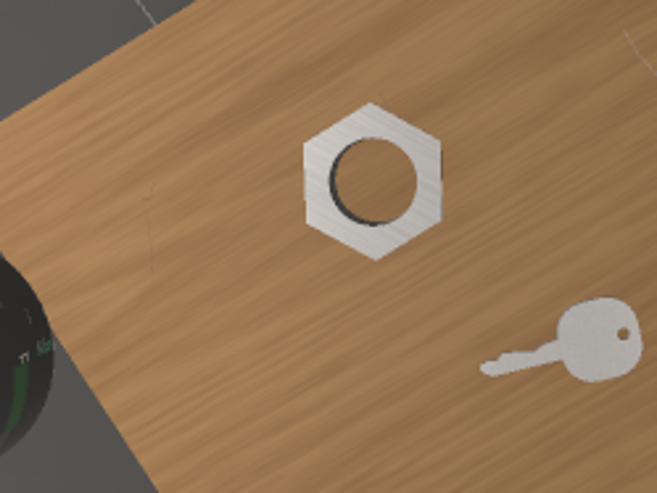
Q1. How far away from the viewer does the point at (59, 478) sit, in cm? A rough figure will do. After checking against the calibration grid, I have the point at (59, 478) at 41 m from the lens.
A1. About 41 centimetres, going by the photo. Is 41 m a typo?

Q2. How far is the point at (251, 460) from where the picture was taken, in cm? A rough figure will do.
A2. The camera is 40 centimetres from the point at (251, 460).

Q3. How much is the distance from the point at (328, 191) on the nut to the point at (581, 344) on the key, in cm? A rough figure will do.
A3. It comes to 9 centimetres.

